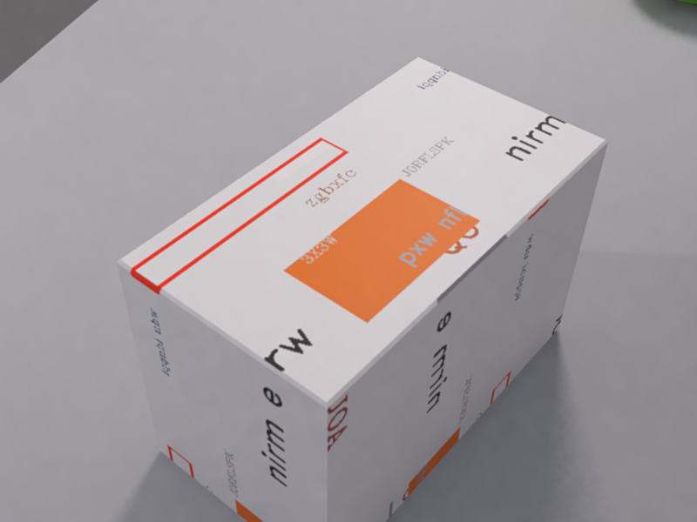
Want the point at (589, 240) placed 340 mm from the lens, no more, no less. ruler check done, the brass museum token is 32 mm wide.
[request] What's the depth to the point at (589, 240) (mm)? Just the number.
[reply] 350
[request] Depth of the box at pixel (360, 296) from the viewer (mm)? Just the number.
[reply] 214
